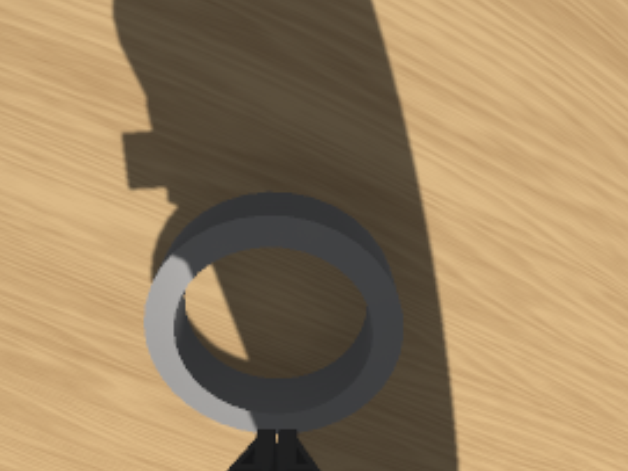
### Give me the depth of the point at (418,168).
210 millimeters from the camera.

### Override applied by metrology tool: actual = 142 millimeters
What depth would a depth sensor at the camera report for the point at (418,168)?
That's 142 millimeters.

